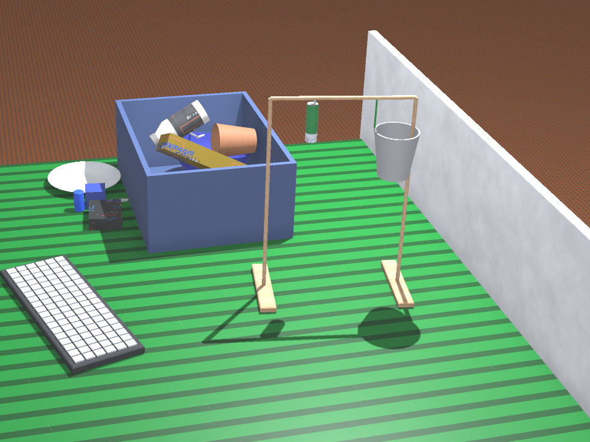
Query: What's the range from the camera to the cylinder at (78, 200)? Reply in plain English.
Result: Along the camera's viewing axis, the cylinder at (78, 200) is 7.4ft out.
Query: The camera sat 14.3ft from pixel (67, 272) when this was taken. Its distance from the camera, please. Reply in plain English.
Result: Pixel (67, 272) sits 14.3ft from the camera.
